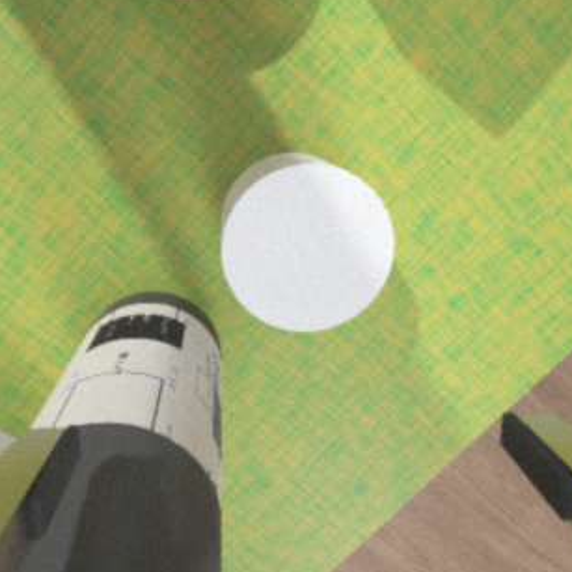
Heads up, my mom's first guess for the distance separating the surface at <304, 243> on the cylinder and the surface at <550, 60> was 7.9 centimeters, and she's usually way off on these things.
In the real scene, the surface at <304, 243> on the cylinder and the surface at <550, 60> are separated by 14.3 centimeters, point to point.
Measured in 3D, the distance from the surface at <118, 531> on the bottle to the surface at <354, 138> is 17 centimeters.
